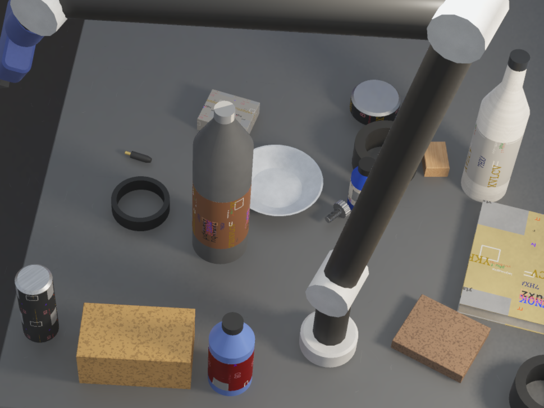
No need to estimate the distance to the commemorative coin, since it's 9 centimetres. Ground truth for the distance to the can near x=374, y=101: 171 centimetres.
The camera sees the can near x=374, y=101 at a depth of 171 centimetres.
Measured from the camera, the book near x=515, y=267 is 157 centimetres away.
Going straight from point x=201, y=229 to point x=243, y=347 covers 19 centimetres.
